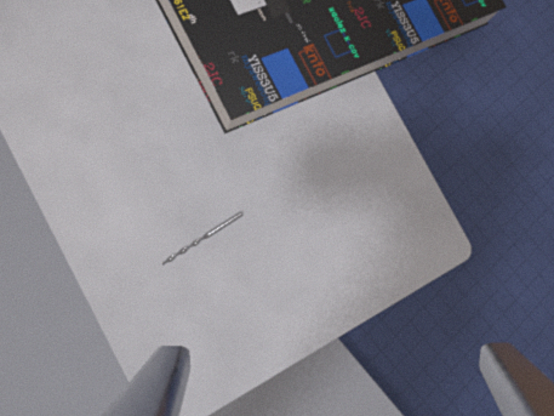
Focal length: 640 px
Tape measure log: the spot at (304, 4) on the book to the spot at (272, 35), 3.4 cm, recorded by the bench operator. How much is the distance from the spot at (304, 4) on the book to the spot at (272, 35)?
3.4 cm
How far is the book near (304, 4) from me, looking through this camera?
about 42.1 cm
